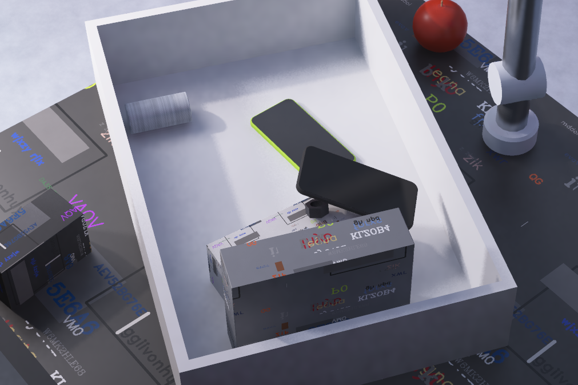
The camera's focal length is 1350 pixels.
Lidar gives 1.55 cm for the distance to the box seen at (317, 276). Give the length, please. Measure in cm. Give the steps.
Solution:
1.55 cm can't be right, so I'll go by the picture.
Distance from the camera ~ 155.3 cm
Edges: (224, 299), (413, 254)
Apparent size = sqrt((413 - 224)**2 + (299 - 254)**2) = 194 px
Actual size = distance from the camera * apparent size / focal length = 155.3 * 194 / 1350 = 22.3 cm
